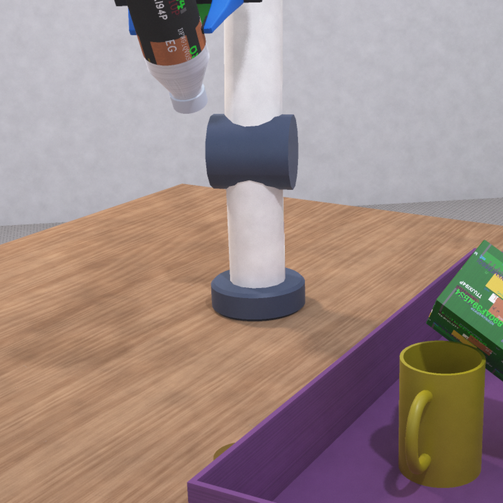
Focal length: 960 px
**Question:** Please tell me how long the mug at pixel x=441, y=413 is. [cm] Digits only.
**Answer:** 12

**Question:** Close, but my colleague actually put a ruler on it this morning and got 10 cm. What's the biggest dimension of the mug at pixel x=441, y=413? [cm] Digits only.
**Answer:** 10

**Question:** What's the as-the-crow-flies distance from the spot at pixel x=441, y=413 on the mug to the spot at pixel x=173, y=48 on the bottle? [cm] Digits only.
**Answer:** 29

